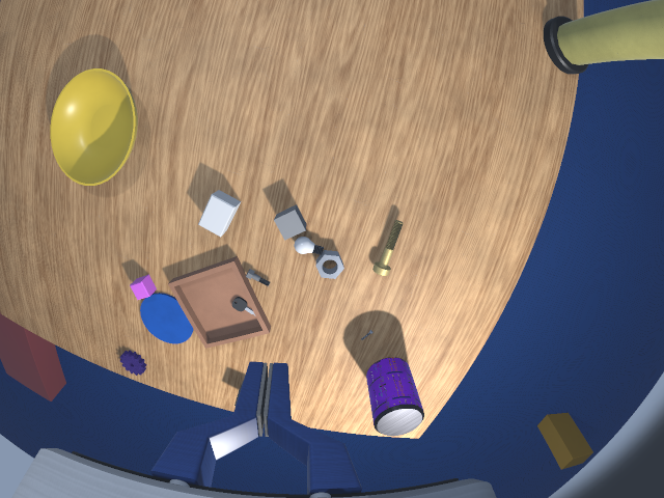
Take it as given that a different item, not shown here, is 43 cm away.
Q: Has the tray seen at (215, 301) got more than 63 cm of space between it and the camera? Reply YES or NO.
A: NO
